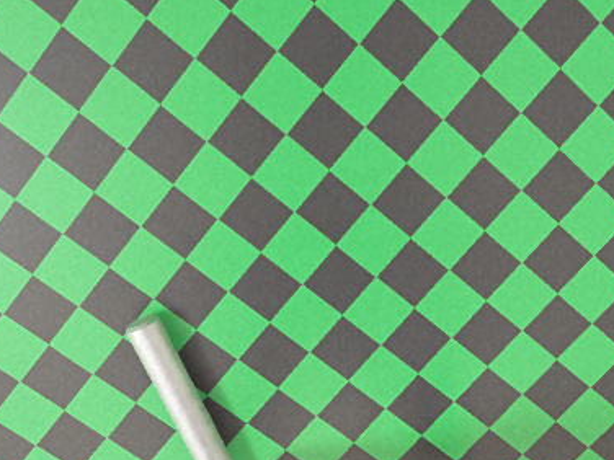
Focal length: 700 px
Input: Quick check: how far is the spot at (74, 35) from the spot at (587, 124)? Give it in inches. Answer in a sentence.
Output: Between the spot at (74, 35) and the spot at (587, 124), the distance is 3.1 inches.
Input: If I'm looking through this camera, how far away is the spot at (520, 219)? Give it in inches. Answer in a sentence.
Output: The distance between the lens and the spot at (520, 219) is 4.4 inches.
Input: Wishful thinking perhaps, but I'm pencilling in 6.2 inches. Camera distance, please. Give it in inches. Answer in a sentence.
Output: The spot at (520, 219) sits 4.4 inches from the camera.
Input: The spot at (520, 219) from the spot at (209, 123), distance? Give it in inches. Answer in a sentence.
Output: The direct distance between the spot at (520, 219) and the spot at (209, 123) works out to 2 inches.
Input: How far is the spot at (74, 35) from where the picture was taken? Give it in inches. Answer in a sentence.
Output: The spot at (74, 35) has a depth from the camera of 4.1 inches.
